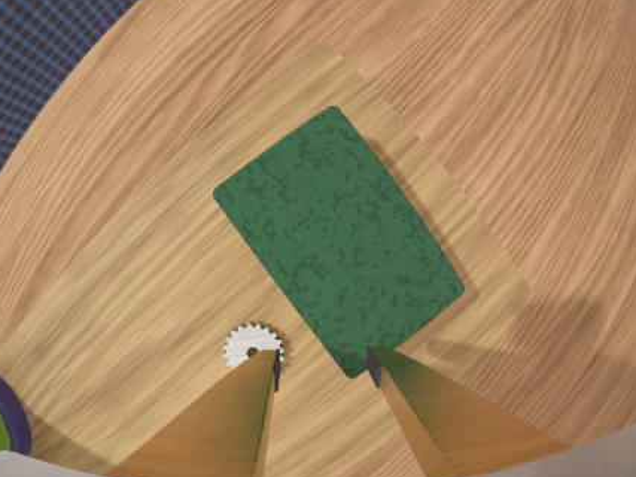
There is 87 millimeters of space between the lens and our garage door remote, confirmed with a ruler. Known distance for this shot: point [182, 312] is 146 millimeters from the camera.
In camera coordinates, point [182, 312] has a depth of 146 millimeters.
